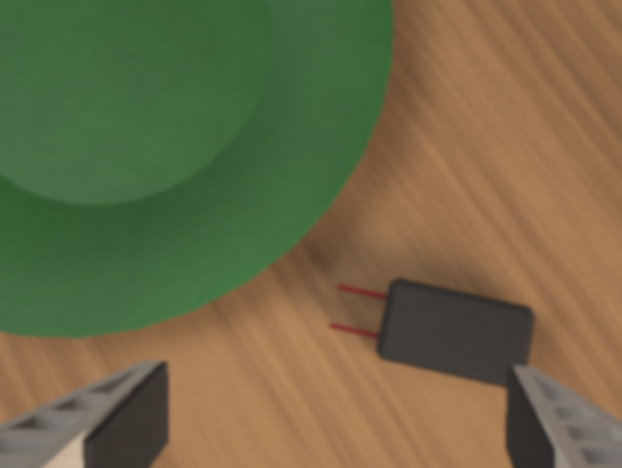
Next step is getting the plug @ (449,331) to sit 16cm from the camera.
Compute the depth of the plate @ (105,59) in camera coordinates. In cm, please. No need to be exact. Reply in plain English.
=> The camera is 24cm from the plate @ (105,59).
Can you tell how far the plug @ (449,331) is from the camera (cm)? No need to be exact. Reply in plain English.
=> It's about 20cm away.
